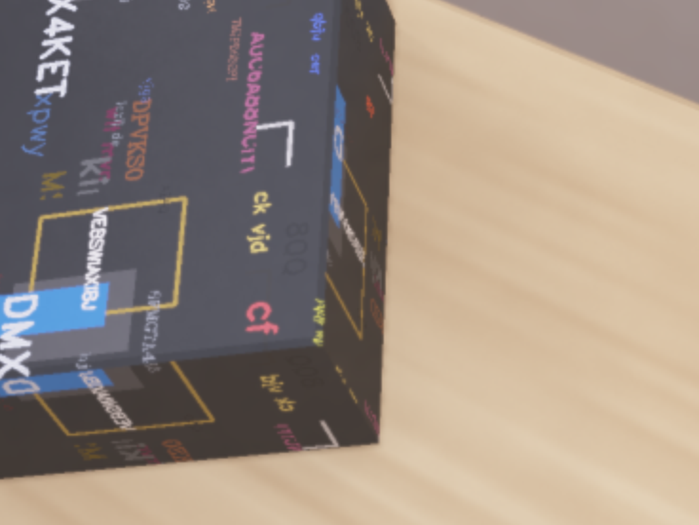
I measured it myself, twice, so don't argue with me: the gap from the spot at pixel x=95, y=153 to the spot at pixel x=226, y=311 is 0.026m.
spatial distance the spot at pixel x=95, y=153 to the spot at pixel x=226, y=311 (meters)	0.026
